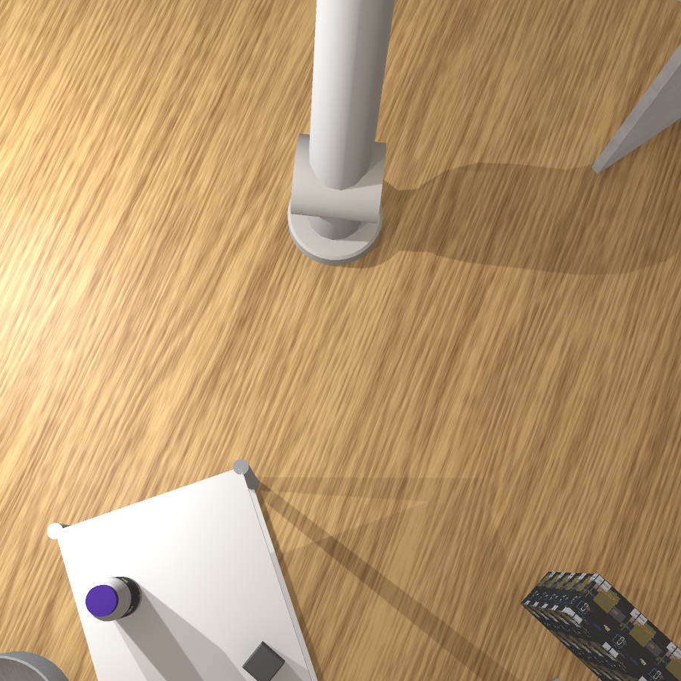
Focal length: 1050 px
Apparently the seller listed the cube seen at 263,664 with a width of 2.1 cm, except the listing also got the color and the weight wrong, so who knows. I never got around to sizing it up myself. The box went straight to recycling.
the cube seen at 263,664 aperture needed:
3.1 cm
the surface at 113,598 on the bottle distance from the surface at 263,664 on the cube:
18.4 cm
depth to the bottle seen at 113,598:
102.8 cm
